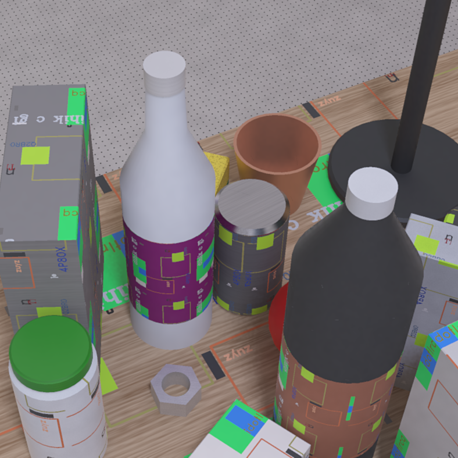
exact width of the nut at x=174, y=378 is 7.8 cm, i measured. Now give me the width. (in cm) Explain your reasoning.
True size ~ 7.8 cm (as stated)
So the width is 7.8 cm.
